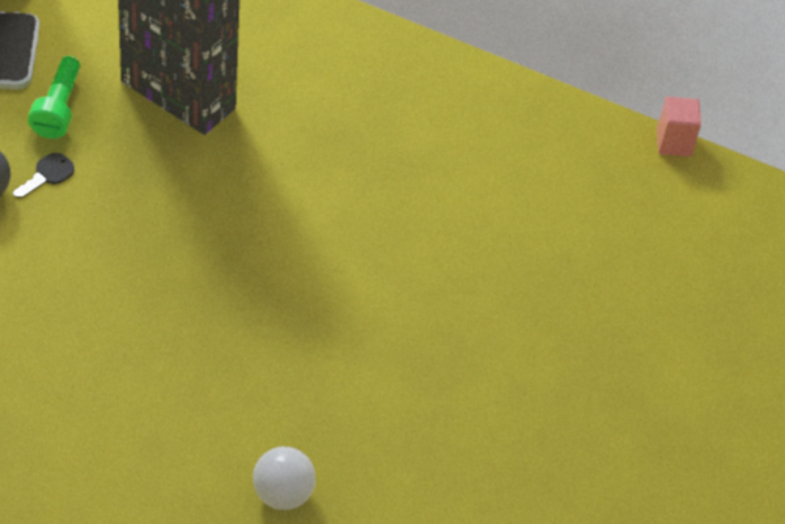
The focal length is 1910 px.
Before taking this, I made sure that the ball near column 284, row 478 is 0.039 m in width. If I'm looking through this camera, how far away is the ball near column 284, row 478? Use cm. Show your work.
Actual size = 3.9 cm (as stated)
Opposite edges: (253, 478), (314, 478)
Apparent size = 314 - 253 = 61 px
Distance = focal length · actual size / apparent size = 1910 · 3.9 / 61 = 122.1 cm
